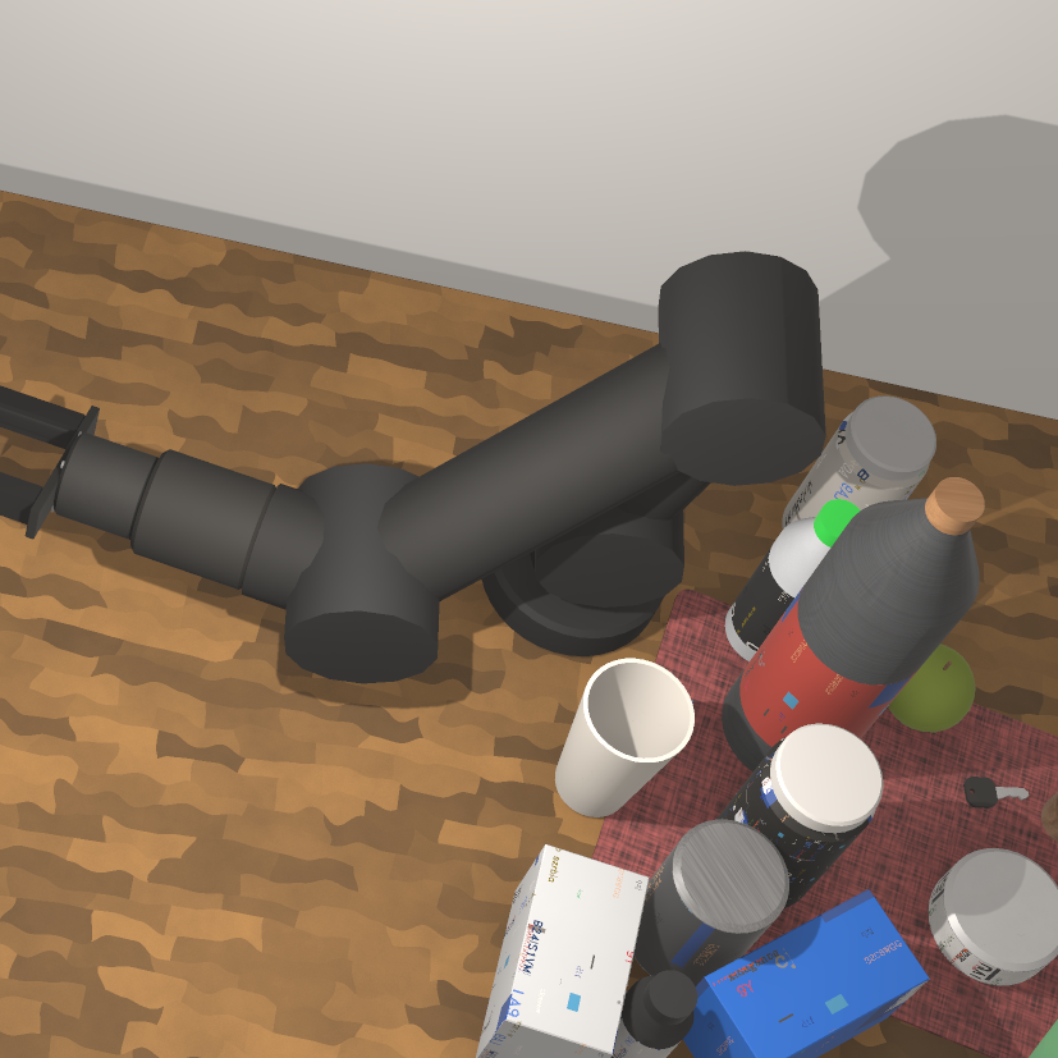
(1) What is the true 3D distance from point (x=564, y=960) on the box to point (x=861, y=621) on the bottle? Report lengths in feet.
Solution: 0.9
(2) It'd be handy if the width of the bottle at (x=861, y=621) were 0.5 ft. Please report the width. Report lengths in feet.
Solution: 0.3
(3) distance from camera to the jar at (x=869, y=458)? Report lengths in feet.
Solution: 5.7
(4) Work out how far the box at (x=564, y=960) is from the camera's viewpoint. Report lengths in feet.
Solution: 5.2
